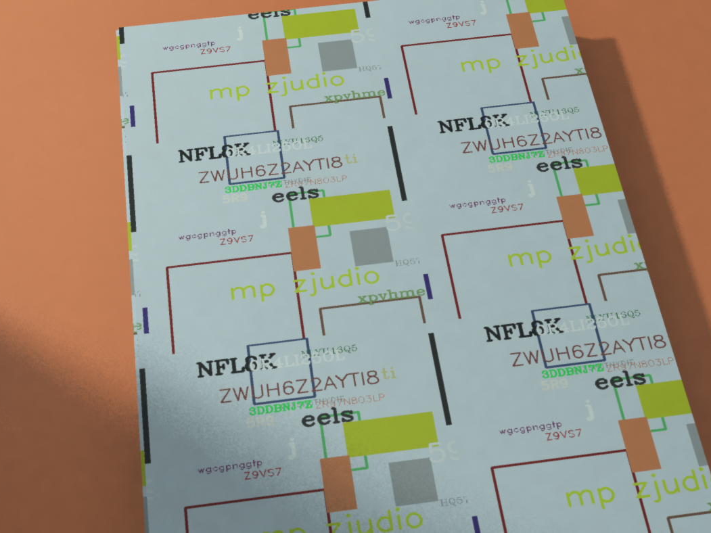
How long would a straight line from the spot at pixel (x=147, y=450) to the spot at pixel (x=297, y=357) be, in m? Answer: approx. 0.047 m
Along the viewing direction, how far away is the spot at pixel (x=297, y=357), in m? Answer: approx. 0.432 m
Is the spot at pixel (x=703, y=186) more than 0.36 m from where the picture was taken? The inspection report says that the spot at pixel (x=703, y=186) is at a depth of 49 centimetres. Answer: yes
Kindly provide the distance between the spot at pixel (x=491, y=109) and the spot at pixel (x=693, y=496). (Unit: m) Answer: approx. 0.139 m
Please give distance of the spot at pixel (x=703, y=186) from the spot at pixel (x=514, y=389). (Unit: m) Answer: approx. 0.108 m
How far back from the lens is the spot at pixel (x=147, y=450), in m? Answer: approx. 0.414 m
